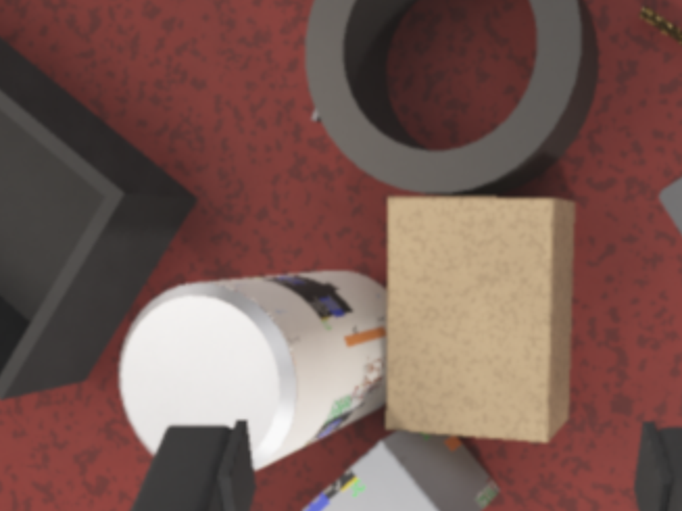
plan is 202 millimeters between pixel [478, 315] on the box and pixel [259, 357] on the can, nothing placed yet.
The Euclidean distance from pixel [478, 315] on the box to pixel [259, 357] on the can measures 91 millimeters.
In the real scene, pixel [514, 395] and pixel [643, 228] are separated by 90 millimeters, point to point.
